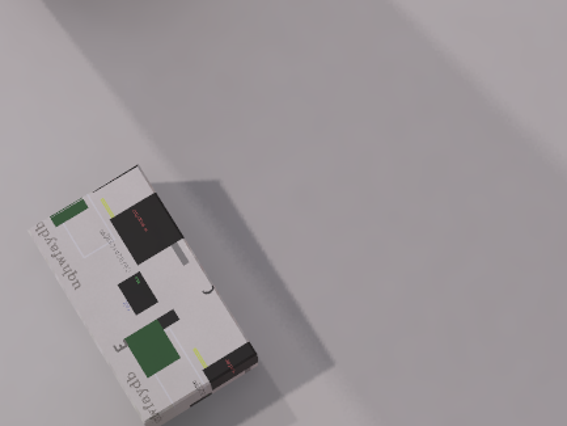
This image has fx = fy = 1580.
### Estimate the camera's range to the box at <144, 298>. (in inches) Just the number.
20.3

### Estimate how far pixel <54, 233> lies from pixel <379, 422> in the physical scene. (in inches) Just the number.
4.9

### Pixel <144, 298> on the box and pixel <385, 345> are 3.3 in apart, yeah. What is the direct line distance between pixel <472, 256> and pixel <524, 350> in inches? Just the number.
1.4

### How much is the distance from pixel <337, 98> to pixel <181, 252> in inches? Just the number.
3.3

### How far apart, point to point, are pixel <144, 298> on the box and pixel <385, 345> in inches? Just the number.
3.3

